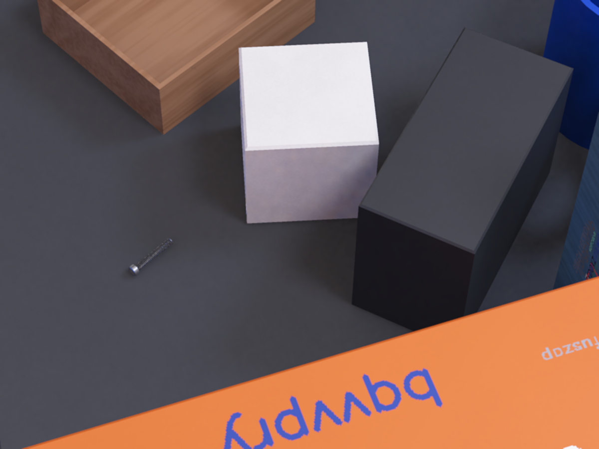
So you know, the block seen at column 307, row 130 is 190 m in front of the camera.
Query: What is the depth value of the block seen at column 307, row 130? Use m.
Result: It looks closer to 0.658 m, so I'd double-check that 190 m.
